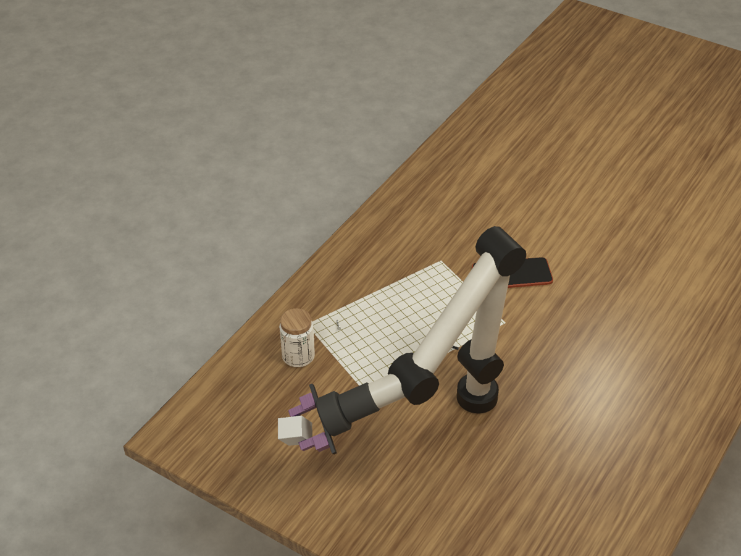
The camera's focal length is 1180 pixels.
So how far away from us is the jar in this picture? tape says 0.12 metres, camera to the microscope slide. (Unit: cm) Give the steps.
Physical size: about 6.1 cm
Edge pixels: (280, 338), (313, 336)
Apparent size = sqrt((313 - 280)^2 + (338 - 336)^2) = 33 px
Depth = focal length * physical size / apparent size = 1180 * 6.1 / 33 = 218.1 cm
